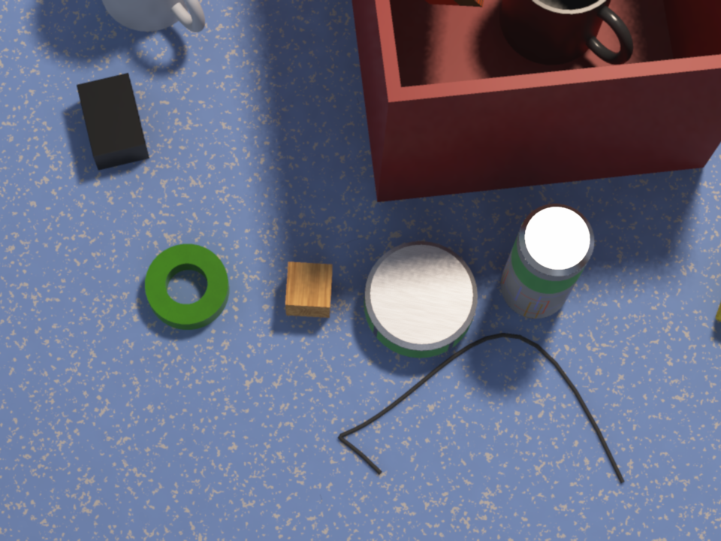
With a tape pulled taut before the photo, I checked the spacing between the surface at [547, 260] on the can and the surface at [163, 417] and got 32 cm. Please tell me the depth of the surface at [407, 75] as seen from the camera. 139 cm
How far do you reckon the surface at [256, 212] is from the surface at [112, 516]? 26 cm
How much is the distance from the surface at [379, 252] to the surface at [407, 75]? 15 cm
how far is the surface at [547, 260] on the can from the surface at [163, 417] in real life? 32 cm
